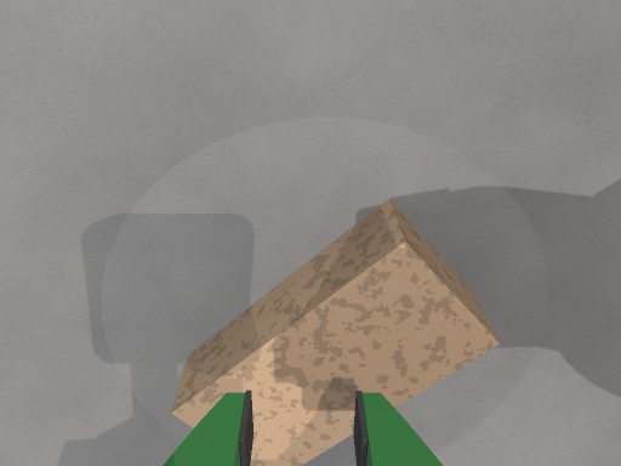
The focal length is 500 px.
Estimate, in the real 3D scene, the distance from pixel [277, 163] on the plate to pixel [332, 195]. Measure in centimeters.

1.8

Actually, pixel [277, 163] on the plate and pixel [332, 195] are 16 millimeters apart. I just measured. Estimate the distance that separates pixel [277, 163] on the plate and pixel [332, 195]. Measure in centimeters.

1.6

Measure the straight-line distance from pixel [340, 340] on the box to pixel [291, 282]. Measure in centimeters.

2.2

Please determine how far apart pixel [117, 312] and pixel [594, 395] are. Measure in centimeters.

14

